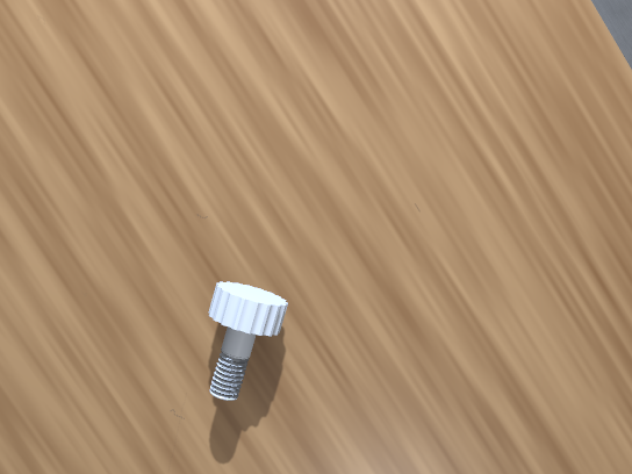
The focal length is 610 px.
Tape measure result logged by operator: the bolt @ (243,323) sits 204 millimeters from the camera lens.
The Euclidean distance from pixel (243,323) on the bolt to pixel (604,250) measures 135 millimeters.
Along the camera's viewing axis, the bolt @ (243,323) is 204 millimeters out.
